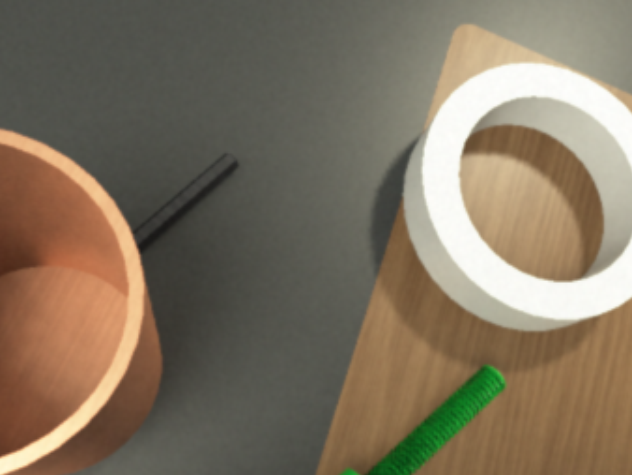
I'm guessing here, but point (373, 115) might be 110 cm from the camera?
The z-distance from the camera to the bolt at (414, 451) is 23 cm.
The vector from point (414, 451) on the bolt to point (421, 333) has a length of 5 cm.
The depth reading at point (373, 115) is 29 cm.
